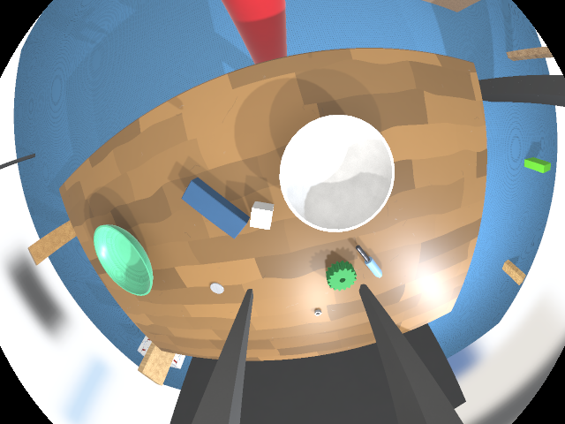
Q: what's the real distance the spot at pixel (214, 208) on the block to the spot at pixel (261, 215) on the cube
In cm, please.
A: 5.2
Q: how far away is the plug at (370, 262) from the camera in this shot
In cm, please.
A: 22.7
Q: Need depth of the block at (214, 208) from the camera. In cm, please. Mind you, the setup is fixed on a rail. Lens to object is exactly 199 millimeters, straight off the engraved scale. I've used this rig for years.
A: 19.9
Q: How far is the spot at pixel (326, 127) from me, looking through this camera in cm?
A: 16.7
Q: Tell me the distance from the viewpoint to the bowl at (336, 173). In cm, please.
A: 19.6
